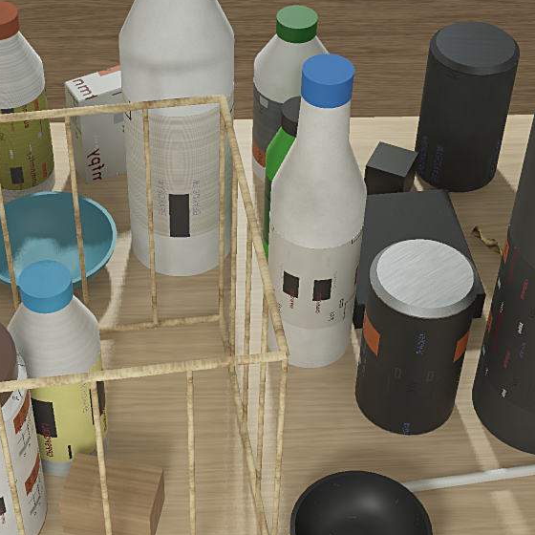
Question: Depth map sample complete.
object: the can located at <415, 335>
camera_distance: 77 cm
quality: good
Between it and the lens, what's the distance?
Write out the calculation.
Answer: Distance = 77.0 cm (given)
No estimate is needed, so the answer is 77.0 cm.
